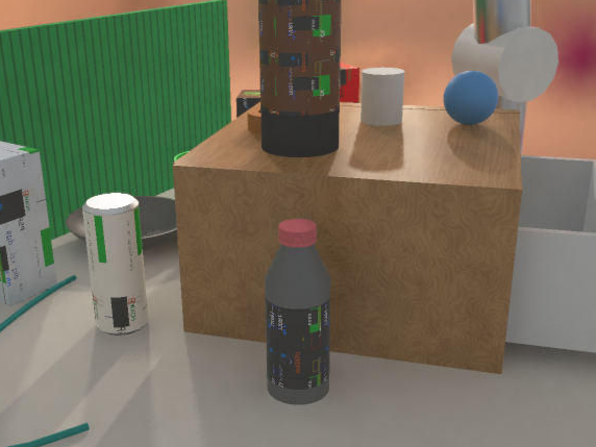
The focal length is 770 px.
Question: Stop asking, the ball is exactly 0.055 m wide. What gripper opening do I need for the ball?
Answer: 0.055 m

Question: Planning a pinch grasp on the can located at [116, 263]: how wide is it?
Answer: about 0.051 m

